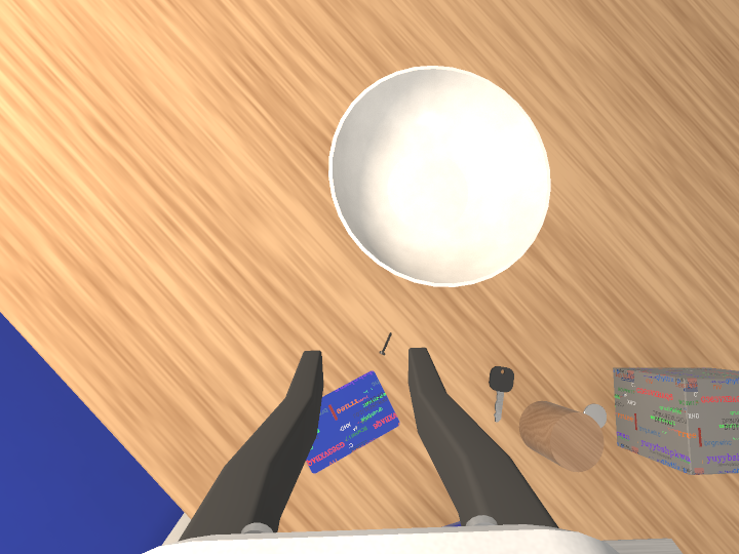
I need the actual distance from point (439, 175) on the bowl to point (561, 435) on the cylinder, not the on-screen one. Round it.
around 25 cm
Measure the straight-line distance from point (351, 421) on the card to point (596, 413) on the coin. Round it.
around 23 cm
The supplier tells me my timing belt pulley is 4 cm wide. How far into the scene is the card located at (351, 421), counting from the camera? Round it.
around 37 cm
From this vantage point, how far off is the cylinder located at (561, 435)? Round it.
around 34 cm
